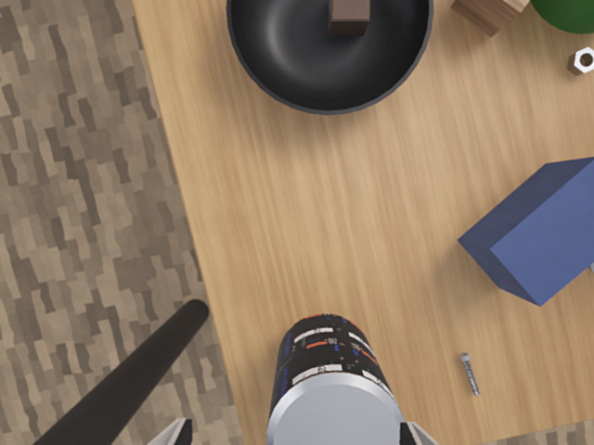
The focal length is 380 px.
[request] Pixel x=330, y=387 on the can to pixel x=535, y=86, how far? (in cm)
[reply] 26.7cm.
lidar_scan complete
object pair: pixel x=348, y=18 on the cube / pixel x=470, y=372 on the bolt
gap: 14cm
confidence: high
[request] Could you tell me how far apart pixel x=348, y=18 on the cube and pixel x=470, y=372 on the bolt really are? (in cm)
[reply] 14cm.
